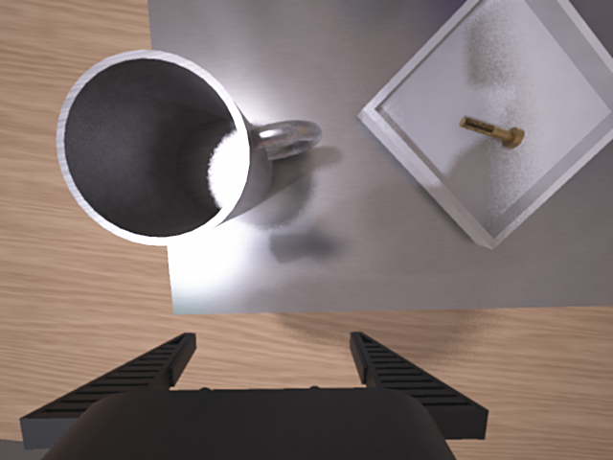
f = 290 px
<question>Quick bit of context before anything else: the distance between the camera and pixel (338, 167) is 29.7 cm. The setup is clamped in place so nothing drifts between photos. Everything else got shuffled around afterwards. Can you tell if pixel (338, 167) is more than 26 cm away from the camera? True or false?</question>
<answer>True.</answer>
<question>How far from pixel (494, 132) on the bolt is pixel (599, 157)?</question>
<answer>About 12.9 cm.</answer>
